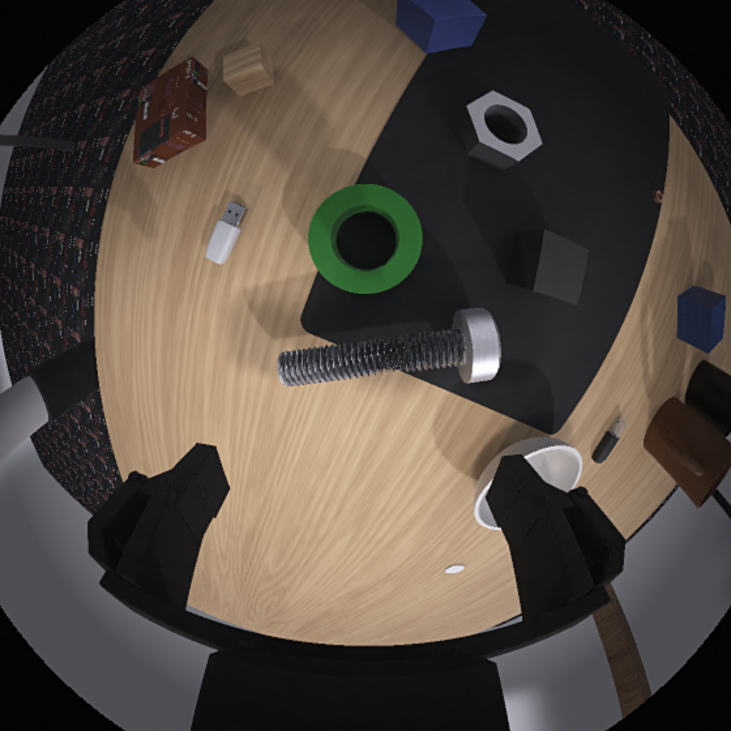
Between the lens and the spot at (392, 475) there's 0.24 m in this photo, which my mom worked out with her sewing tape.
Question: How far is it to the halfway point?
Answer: 0.12 m

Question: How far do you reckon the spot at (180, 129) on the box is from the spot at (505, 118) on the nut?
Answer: 0.22 m

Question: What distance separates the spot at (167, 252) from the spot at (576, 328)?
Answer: 0.34 m

